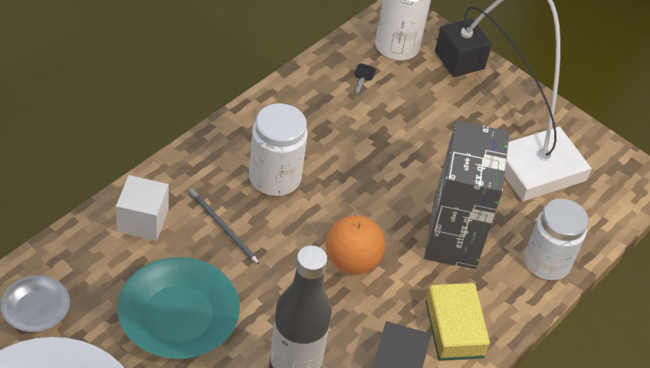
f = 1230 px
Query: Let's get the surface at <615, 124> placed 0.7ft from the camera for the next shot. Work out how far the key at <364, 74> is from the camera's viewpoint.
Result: It's about 5.7ft away.
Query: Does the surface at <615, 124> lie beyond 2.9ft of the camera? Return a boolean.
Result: True
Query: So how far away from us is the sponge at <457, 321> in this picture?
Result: It's roughly 4.8ft from the lens.
